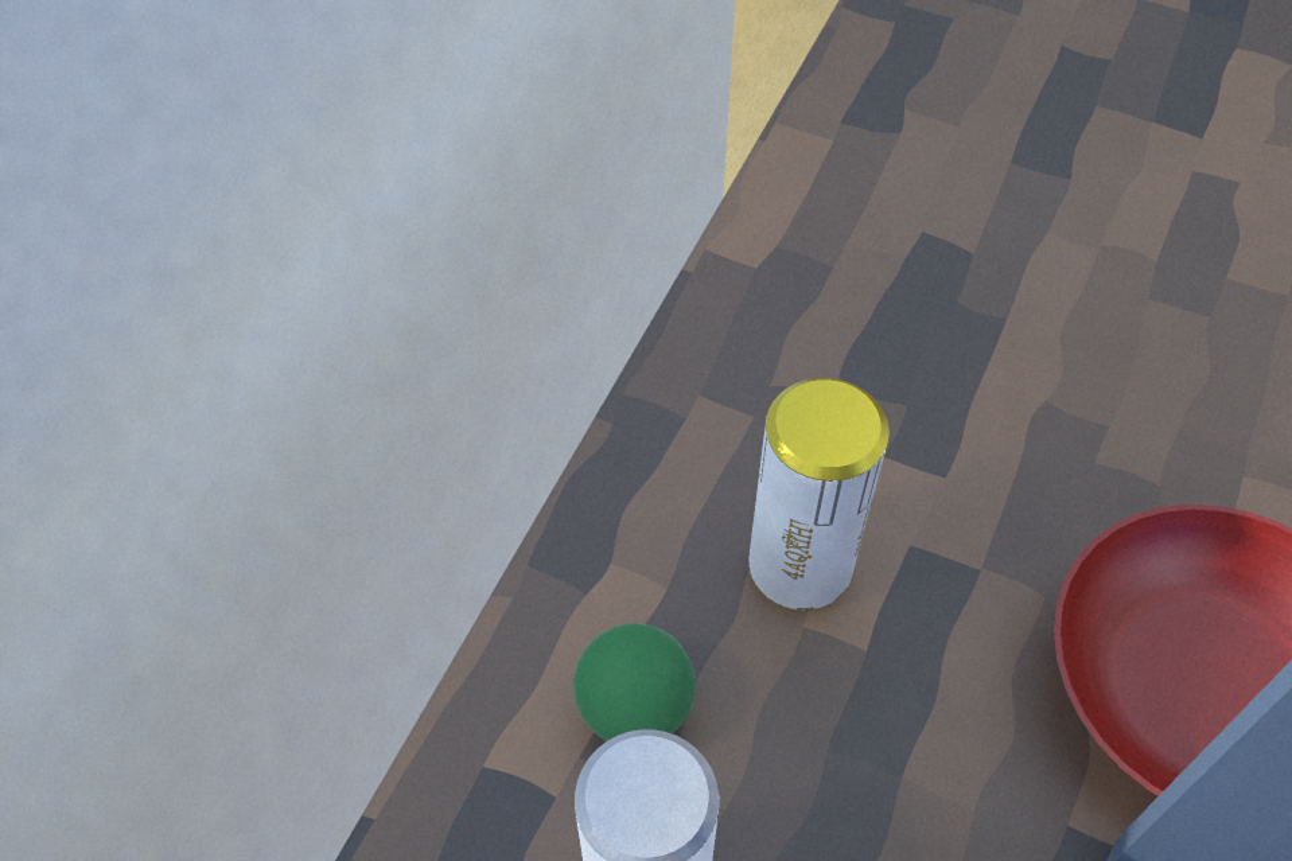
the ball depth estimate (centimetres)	59.9
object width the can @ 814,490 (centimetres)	5.1
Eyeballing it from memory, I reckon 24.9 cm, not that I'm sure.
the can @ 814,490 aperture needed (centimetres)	5.1
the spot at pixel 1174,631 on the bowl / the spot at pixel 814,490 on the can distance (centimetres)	22.2
